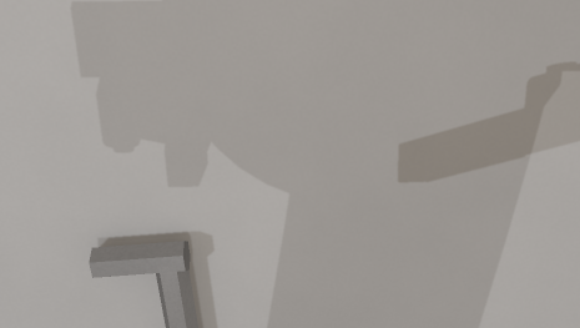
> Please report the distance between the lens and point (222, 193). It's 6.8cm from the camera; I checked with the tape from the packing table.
6.8cm
